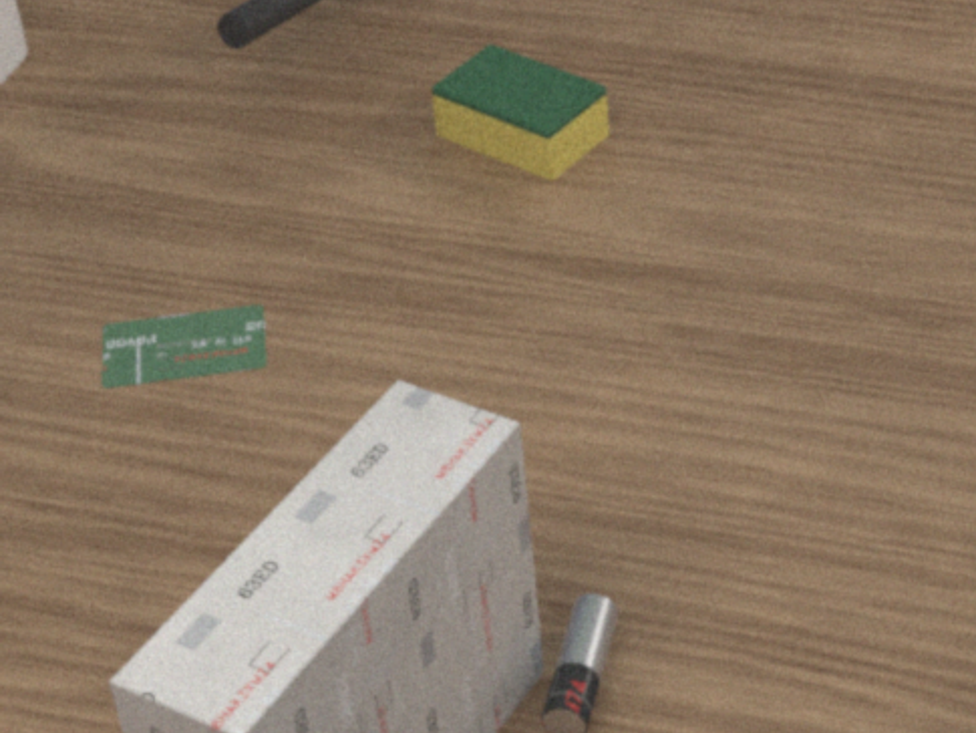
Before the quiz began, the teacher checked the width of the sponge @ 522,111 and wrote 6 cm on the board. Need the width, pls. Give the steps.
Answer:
Actual size = 6.0 cm (given)
Answer: 6.0 cm
